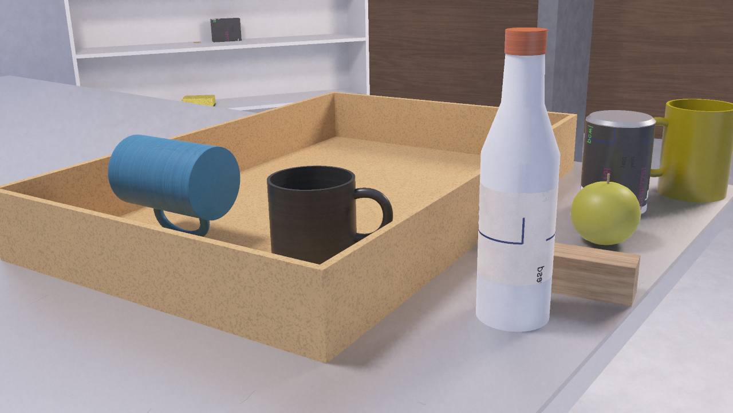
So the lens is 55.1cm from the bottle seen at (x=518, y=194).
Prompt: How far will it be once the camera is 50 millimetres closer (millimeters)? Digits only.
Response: 501

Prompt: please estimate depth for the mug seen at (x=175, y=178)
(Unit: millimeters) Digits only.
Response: 703

